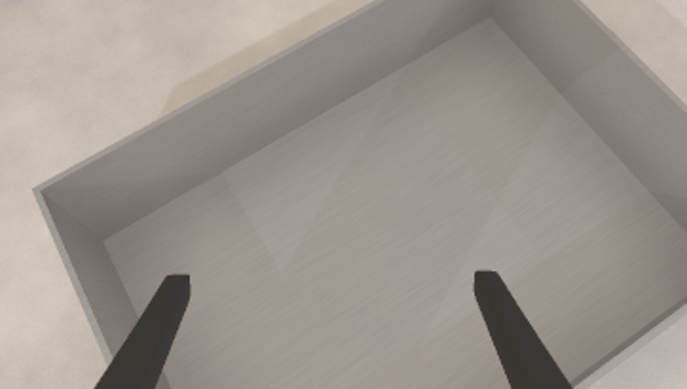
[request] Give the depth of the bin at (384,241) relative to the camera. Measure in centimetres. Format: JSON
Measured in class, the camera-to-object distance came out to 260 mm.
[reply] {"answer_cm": 26}
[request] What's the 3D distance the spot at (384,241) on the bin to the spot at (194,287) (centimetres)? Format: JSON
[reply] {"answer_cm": 7.1}
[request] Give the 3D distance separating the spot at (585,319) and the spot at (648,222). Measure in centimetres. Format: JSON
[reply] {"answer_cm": 4.4}
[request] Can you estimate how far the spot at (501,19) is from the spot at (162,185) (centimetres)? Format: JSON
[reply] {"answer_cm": 15.2}
